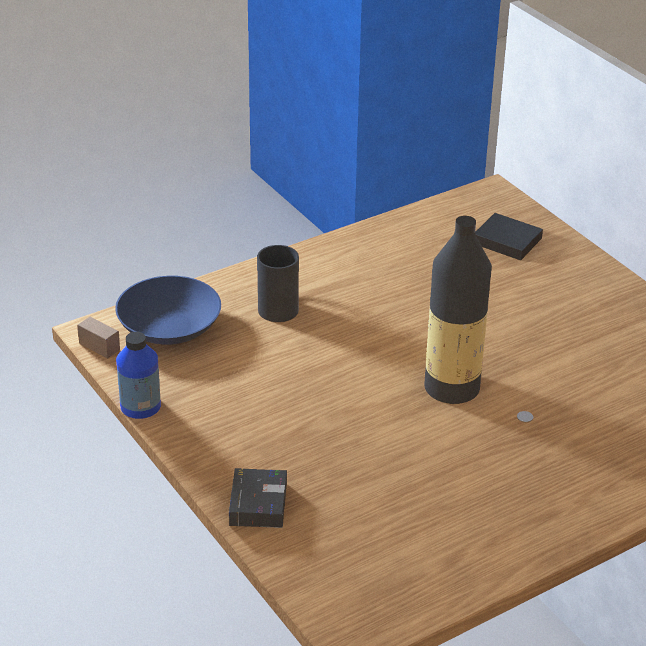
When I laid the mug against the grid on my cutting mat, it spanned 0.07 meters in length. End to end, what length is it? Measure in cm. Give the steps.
Physical span ≈ 7.0 cm (given)
There's nothing to calculate: the length is 7.0 cm.
